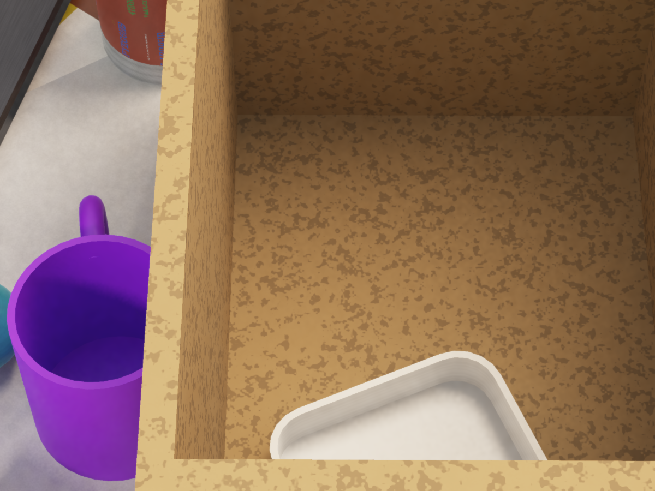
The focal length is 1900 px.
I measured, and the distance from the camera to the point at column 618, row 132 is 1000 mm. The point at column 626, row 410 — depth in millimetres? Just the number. 912
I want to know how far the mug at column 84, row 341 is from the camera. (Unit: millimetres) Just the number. 928
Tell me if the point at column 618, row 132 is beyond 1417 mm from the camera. no
